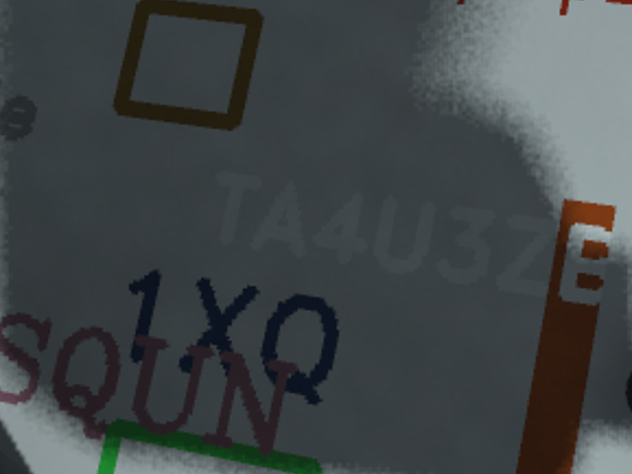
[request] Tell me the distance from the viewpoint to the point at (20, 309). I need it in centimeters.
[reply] ~22.4 cm
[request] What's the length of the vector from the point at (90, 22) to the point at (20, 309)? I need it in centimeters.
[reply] ~5.4 cm
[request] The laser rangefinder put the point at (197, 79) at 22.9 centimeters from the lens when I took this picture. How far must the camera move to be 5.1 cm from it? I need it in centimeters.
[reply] 17.8 cm
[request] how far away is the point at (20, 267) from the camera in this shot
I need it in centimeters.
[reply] ~23.2 cm
